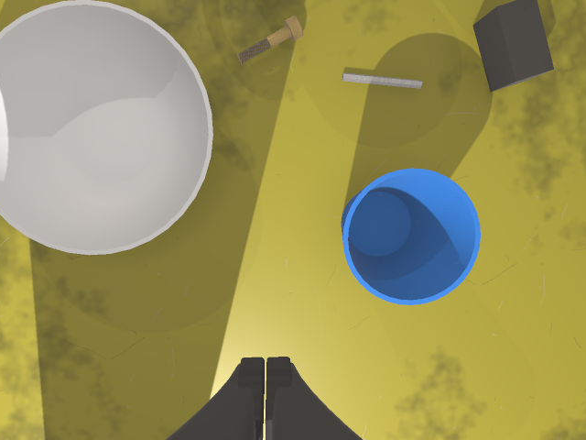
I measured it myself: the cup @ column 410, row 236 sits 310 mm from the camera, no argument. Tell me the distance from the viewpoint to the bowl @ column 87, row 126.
296 mm.
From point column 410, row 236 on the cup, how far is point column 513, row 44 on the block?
143 mm.
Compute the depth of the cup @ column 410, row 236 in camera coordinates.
310 mm.
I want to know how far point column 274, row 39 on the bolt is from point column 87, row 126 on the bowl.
149 mm.
